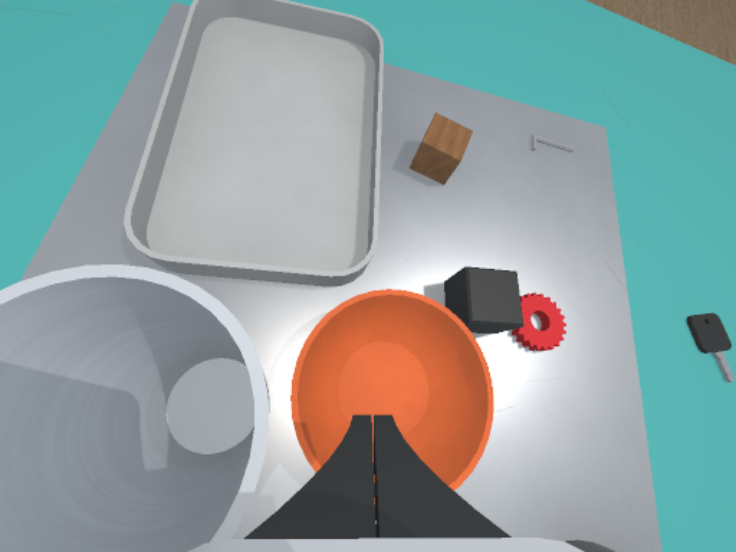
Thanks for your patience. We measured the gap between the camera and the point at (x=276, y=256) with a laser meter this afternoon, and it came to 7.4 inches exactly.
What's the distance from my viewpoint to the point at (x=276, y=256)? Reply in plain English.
Depth: 7.4 inches.
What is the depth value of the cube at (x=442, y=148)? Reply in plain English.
It's 8 inches away.
